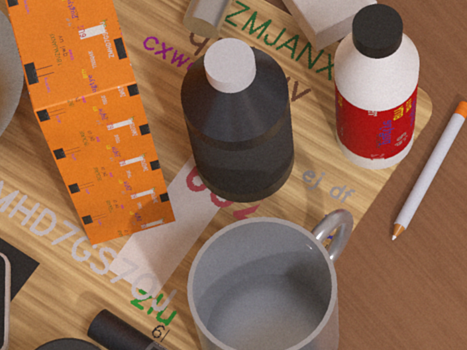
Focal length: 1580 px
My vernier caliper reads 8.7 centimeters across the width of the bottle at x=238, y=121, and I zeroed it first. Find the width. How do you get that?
Real span ~ 8.7 cm (your figure)
No estimate is needed, so the answer is 8.7 cm.
